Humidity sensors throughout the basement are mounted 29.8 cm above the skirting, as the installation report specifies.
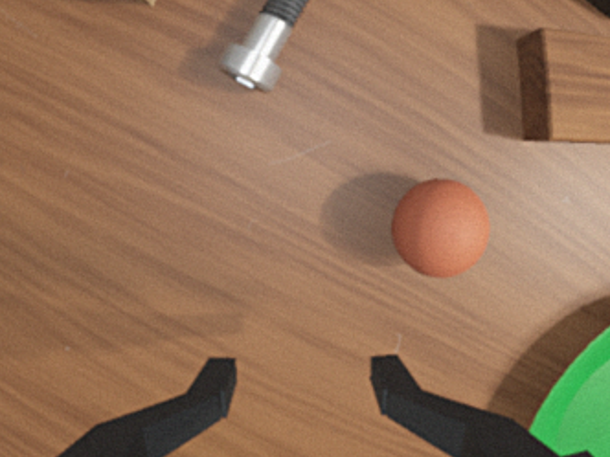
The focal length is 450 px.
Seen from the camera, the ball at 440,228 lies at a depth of 15.7 cm.
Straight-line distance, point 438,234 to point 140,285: 13.2 cm.
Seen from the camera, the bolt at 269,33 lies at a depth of 16.3 cm.
